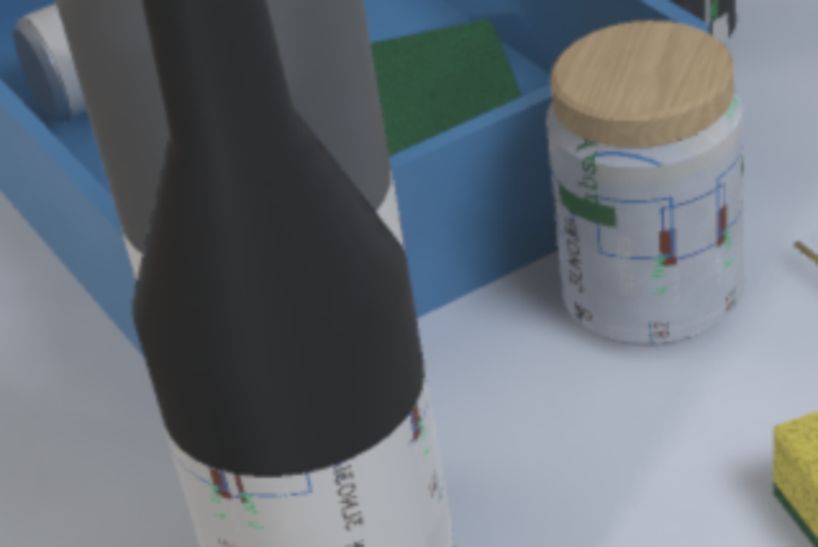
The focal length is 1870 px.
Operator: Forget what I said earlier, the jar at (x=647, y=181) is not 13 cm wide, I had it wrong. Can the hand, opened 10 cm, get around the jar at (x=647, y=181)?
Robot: yes
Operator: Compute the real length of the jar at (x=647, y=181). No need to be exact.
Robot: 12 cm
